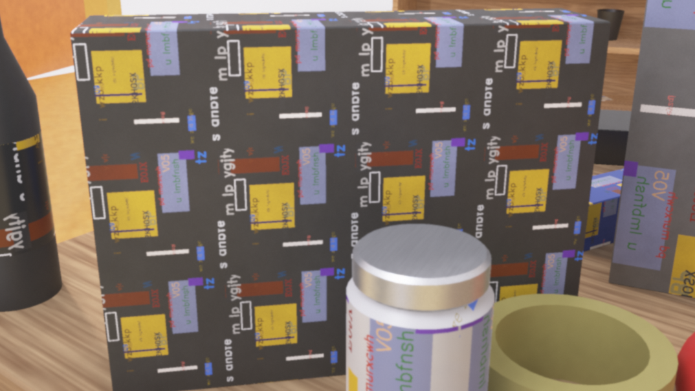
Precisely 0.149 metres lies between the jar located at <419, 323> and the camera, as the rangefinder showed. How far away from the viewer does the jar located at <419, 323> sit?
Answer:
0.149 metres
